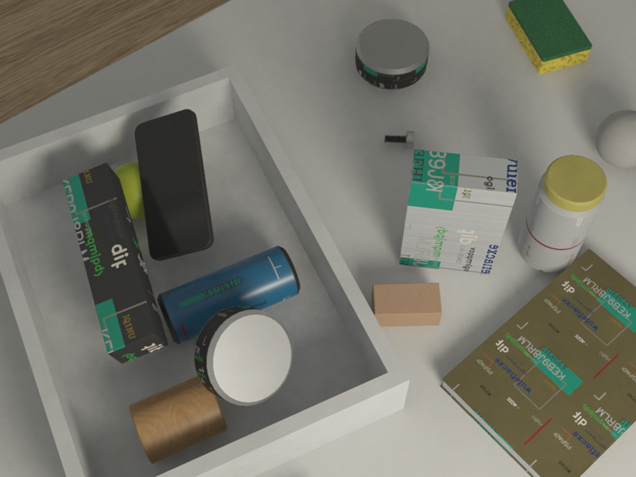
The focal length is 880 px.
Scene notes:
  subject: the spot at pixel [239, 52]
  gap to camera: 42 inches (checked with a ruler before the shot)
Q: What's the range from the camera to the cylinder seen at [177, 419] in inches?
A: 30.7
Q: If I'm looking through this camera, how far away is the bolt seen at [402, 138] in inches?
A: 38.7
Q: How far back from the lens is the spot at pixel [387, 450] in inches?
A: 32.4
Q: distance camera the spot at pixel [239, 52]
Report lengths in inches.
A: 42
